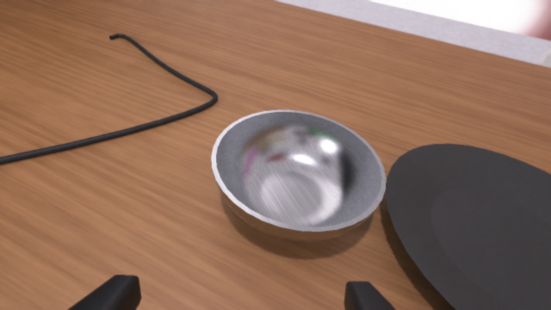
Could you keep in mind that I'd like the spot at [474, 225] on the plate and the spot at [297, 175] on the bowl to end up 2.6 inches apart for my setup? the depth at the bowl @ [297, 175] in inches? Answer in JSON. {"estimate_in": 9.6}
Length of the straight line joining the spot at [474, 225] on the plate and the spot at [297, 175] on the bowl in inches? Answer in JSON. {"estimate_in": 5.6}
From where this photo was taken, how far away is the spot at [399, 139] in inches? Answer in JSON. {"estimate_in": 12.2}
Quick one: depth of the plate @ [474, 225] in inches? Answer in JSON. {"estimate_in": 8.9}
